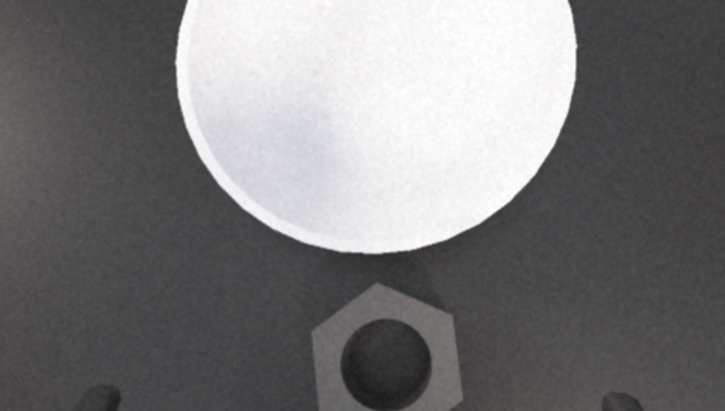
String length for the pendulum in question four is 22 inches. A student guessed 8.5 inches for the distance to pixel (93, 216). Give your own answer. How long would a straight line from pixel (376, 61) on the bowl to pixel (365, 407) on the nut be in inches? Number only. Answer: 4.1
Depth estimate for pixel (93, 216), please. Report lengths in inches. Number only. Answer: 7.6
